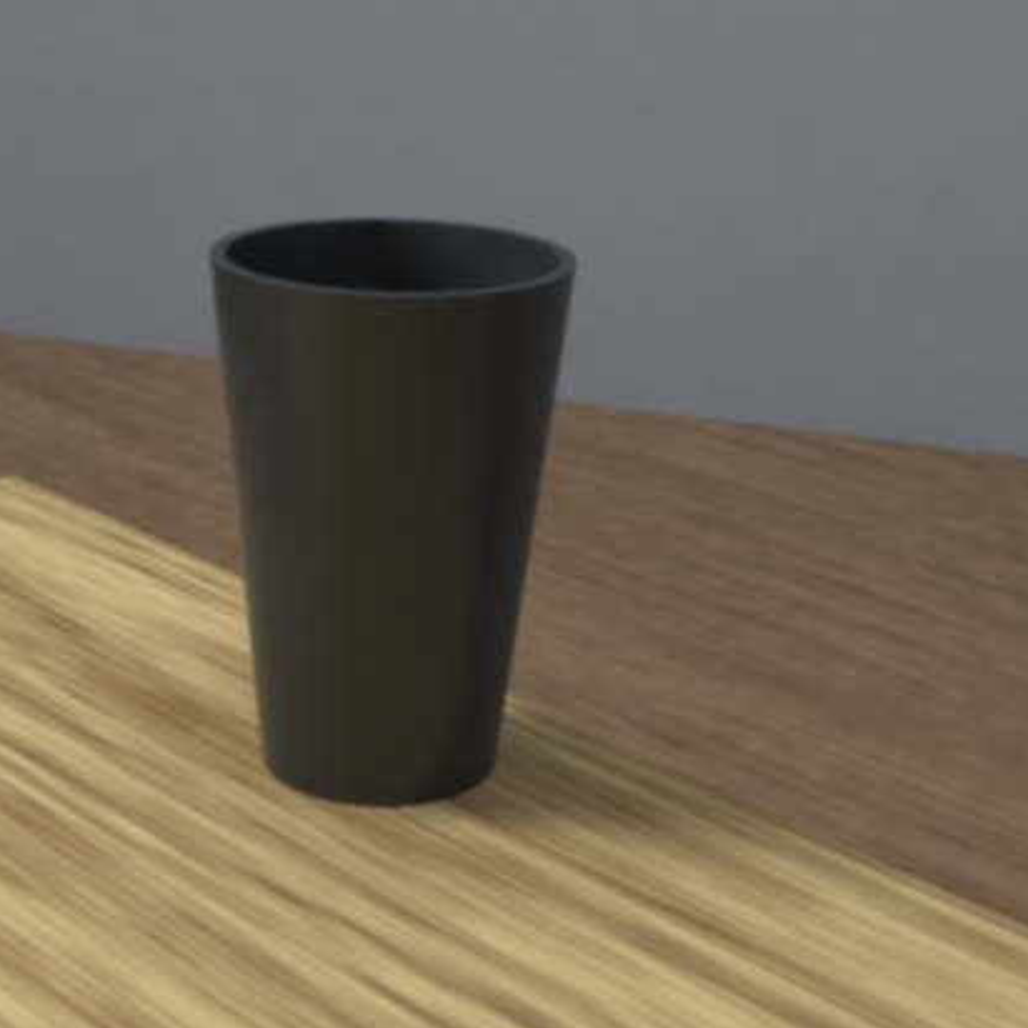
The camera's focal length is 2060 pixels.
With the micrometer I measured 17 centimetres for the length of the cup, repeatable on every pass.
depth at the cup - 53 centimetres
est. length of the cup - 17 centimetres
